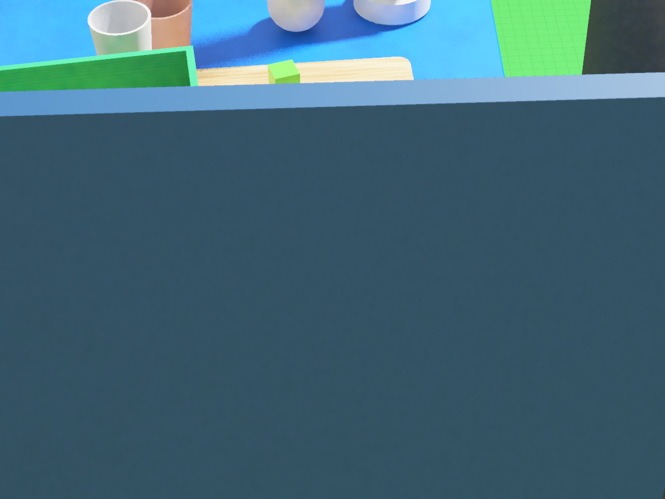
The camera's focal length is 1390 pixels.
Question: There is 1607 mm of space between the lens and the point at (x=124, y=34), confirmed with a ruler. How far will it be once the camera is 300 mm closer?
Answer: 1307 mm.

